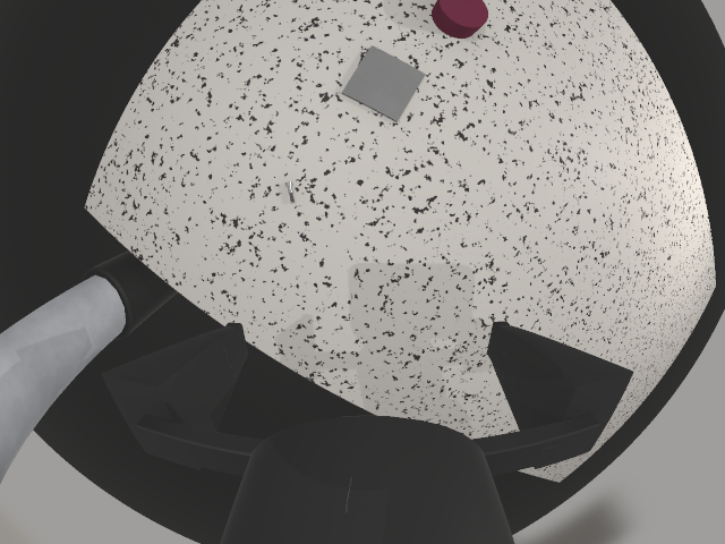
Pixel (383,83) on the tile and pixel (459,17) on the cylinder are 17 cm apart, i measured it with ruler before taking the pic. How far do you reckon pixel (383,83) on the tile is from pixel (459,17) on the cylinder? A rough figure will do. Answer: 17 cm.
